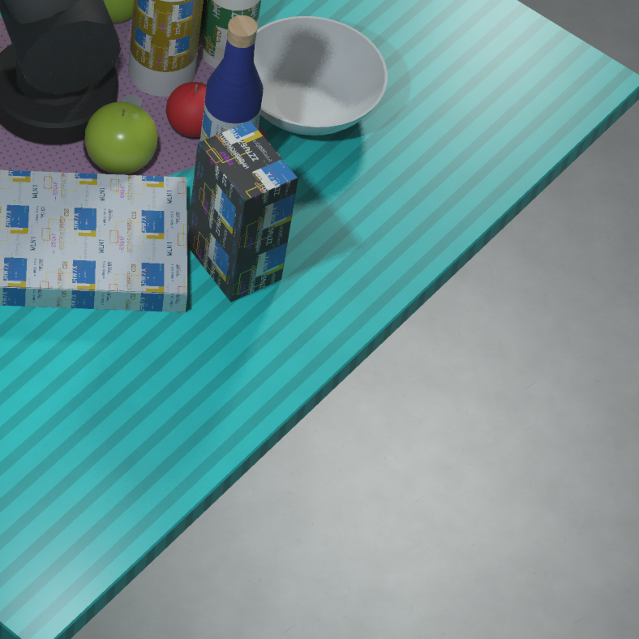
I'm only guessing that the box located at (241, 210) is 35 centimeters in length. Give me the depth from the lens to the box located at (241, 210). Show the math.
Physical span ≈ 19.3 cm
Edges: (231, 301), (252, 123)
Apparent span = √((252 - 231)² + (301 - 123)²) = 179 px
Focal length ≈ 2490 px
Depth = focal length × physical span / apparent span = 2490 × 19.3 / 179 = 268.5 cm
